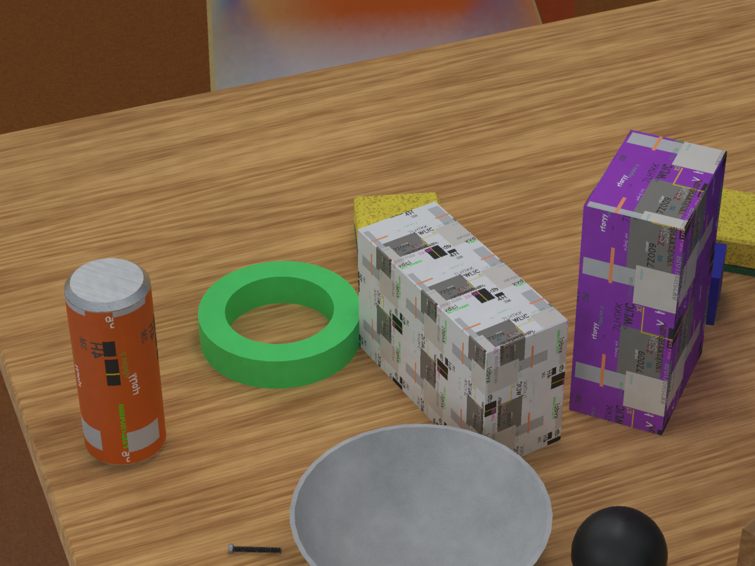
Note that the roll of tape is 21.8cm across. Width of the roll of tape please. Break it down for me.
Physical span = 21.8 cm (from the question)
So the width is 21.8 cm.
